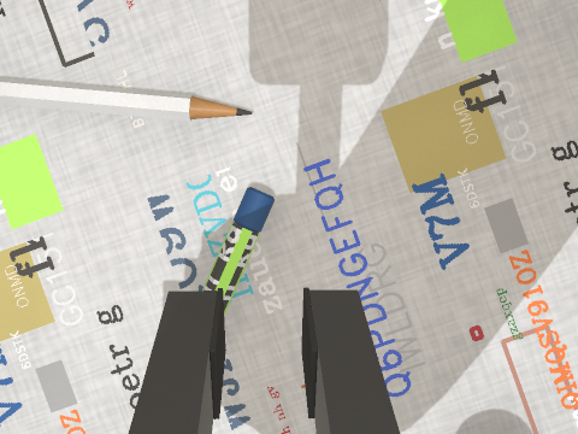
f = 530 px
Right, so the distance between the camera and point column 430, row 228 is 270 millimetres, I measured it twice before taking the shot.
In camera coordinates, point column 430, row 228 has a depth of 270 millimetres.
